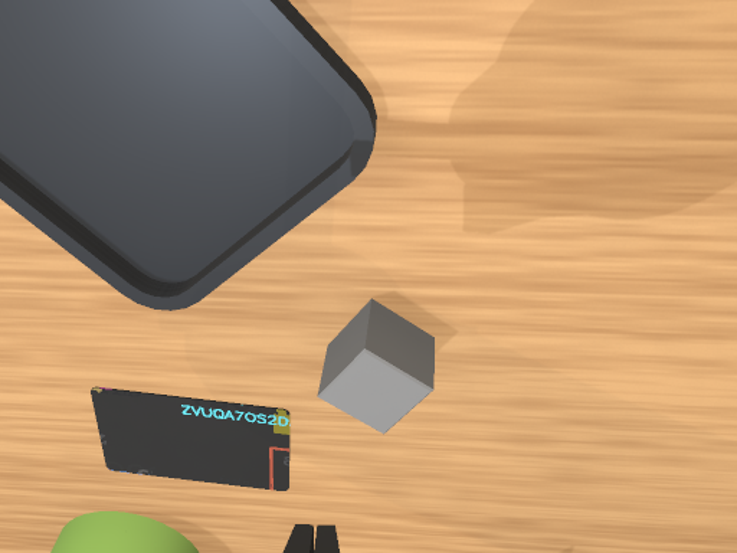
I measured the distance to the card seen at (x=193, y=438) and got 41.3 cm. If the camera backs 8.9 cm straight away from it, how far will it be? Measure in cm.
50.2 cm
